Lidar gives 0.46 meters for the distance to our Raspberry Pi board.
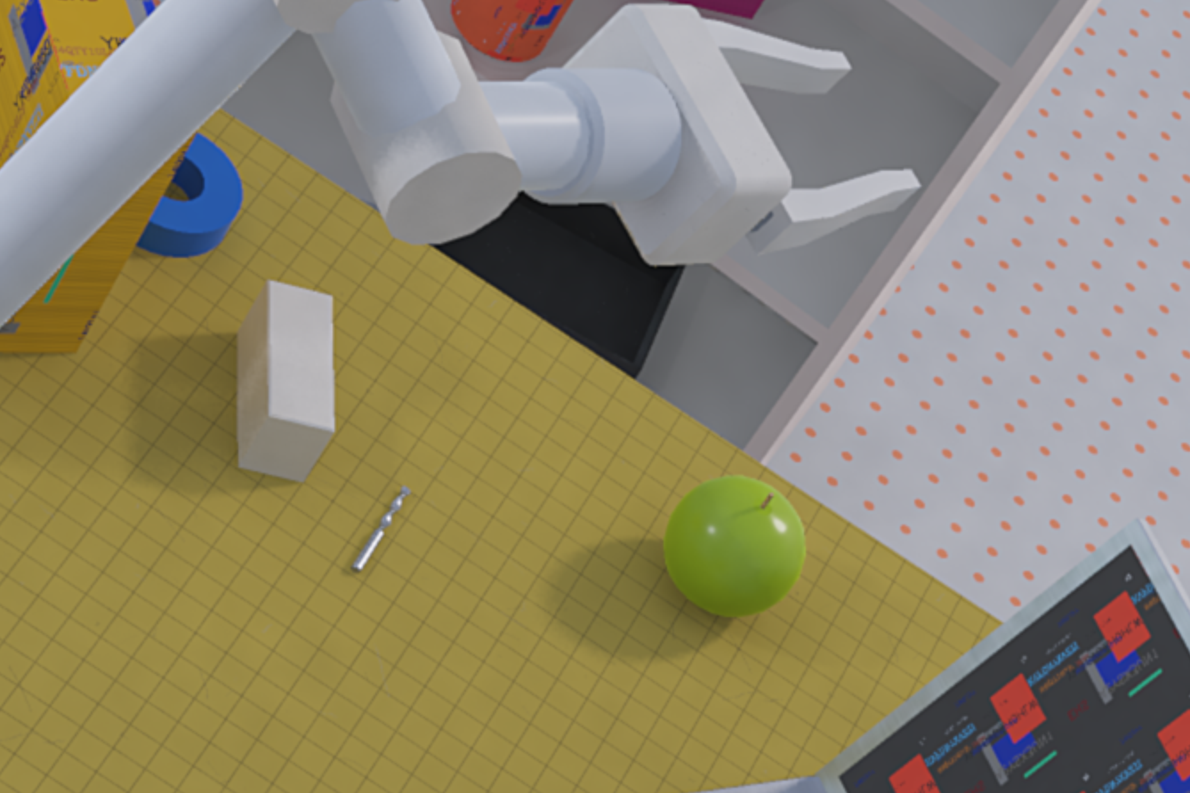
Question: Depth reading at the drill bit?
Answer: 2.33 meters

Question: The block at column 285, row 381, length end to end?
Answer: 0.09 meters

